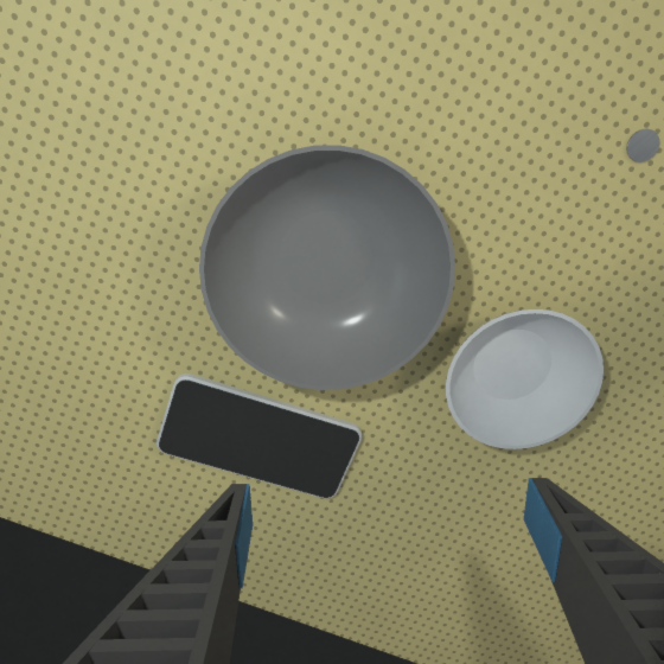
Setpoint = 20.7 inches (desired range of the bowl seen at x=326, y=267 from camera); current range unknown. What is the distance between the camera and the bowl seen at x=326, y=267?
Its depth is about 16.7 inches.

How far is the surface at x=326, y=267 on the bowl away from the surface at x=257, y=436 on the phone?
Looks like 5.8 inches.

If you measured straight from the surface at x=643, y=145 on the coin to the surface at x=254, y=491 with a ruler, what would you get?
I get 15.4 inches.

